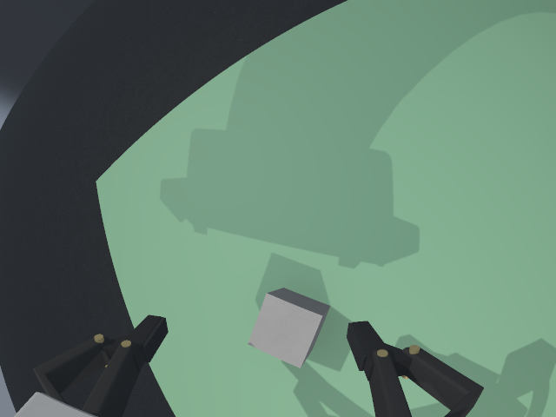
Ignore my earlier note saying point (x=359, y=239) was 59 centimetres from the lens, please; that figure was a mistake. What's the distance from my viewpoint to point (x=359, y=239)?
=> Around 18.1 centimetres.
